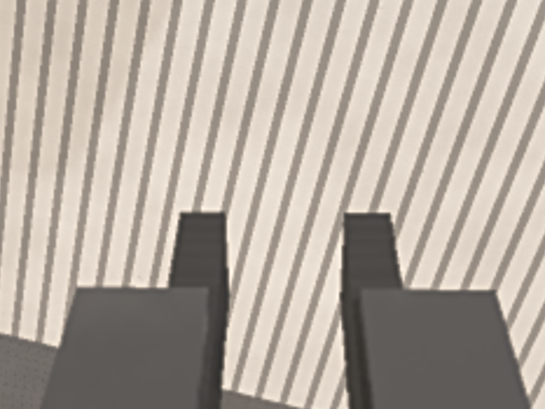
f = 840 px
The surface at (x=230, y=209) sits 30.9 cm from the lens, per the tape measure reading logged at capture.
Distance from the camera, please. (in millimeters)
309
